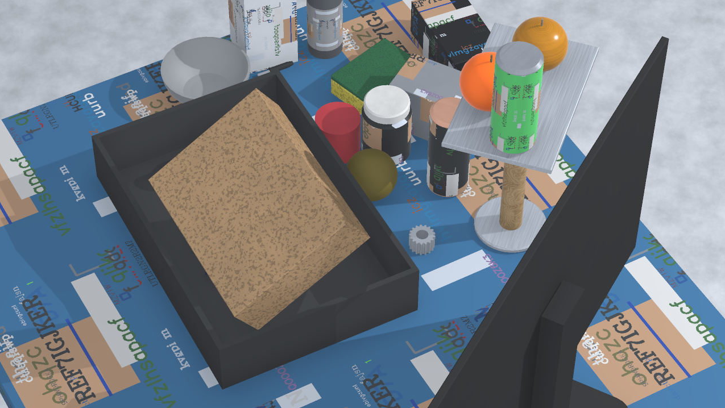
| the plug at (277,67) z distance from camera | 274cm. |
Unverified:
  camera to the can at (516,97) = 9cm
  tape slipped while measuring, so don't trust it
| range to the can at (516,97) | 225cm. |
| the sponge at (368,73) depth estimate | 270cm. |
